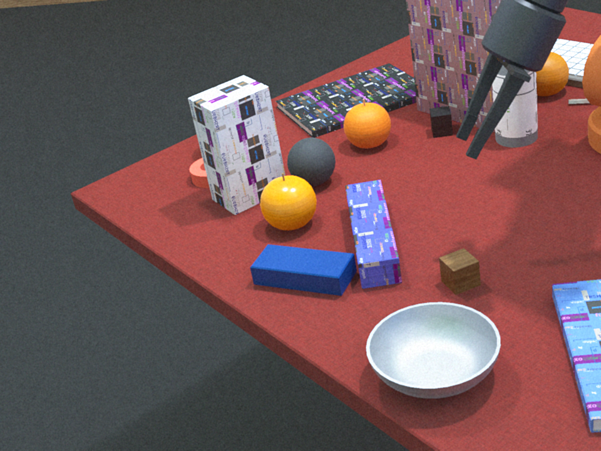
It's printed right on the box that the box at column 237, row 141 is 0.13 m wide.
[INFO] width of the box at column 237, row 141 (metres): 0.13
